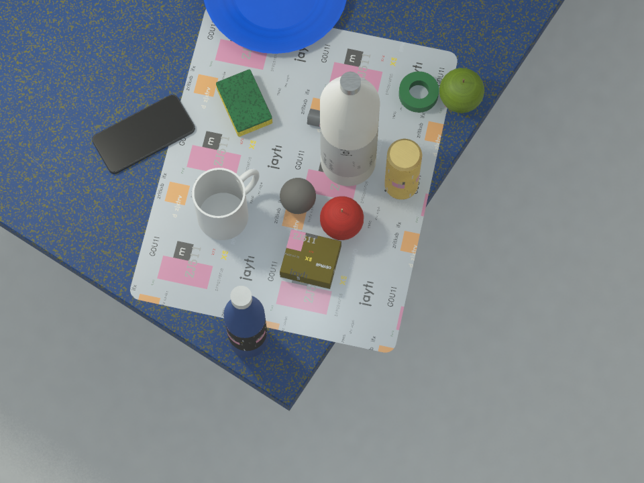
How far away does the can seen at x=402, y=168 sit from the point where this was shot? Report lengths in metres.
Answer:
2.6 metres
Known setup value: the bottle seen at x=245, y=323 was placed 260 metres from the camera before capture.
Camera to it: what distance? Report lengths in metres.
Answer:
It looks closer to 2.49 metres, so I'd double-check that 260 metres.
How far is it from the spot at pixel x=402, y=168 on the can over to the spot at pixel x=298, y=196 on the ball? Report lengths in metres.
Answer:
0.18 metres
